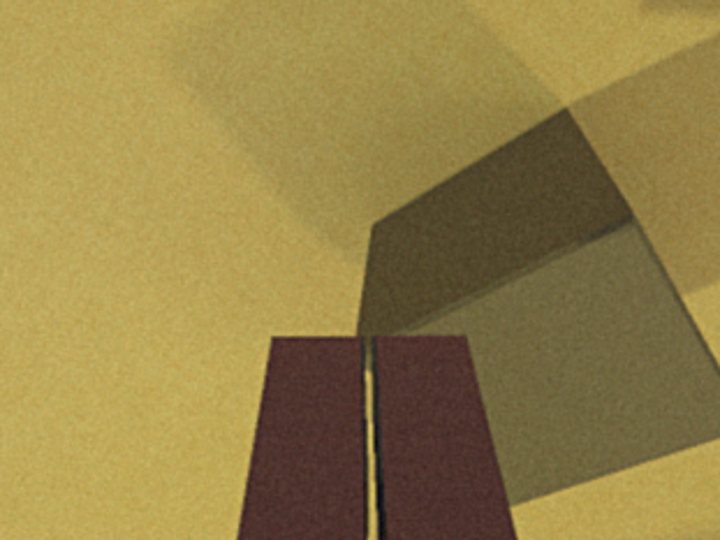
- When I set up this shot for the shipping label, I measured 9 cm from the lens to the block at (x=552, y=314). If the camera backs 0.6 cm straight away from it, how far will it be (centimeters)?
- Going by the figure you gave, it's 9.6 cm.
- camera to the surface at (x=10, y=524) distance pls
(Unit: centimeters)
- 21.7 cm from the camera.
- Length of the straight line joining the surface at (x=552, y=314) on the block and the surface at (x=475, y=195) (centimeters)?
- I get 3.2 cm.
